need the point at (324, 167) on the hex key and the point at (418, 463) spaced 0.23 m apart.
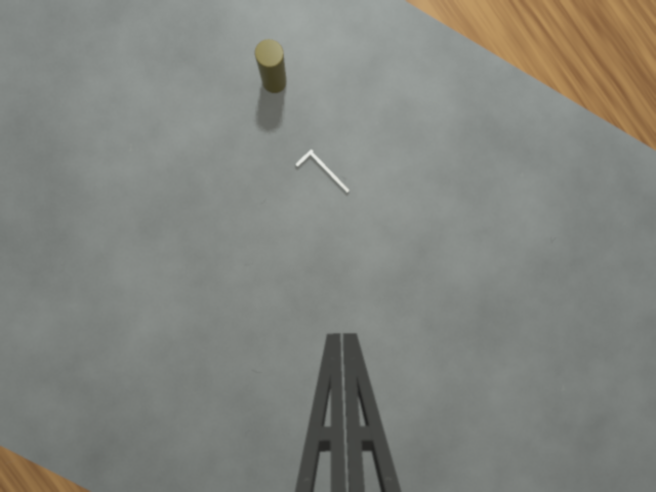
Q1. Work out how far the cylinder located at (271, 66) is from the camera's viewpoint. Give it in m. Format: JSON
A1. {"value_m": 0.191}

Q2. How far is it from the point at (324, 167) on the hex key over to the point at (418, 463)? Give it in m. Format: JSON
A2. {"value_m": 0.204}

